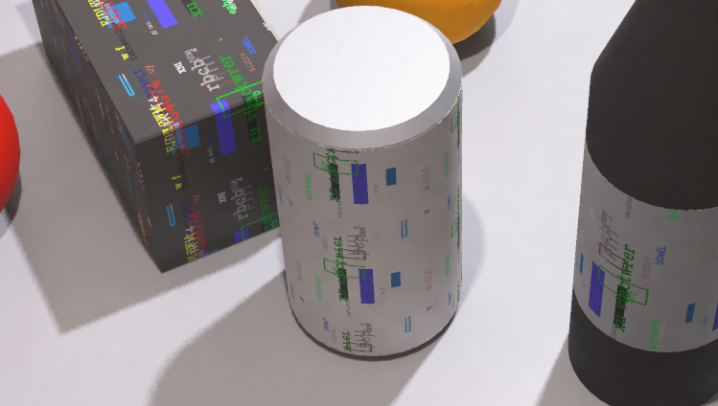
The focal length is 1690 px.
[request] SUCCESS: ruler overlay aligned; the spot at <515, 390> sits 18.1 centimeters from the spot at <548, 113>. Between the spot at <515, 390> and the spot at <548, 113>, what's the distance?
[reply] According to the information above, 18.1 centimeters.
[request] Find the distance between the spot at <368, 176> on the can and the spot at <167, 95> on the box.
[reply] It comes to 13.5 centimeters.
